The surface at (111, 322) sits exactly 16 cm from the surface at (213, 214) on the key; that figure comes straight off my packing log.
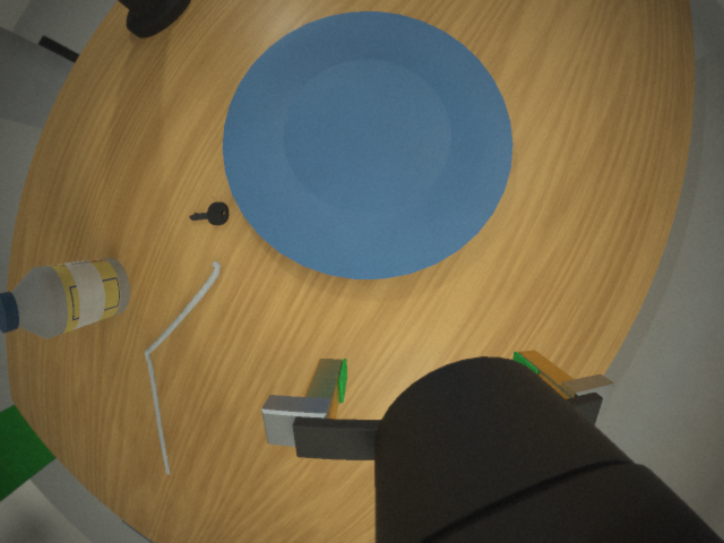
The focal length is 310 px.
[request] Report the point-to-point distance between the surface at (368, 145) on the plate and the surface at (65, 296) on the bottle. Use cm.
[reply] about 24.1 cm
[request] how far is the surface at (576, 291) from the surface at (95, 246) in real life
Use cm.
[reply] about 42.8 cm
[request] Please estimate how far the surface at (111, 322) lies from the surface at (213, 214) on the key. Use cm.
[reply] 16 cm
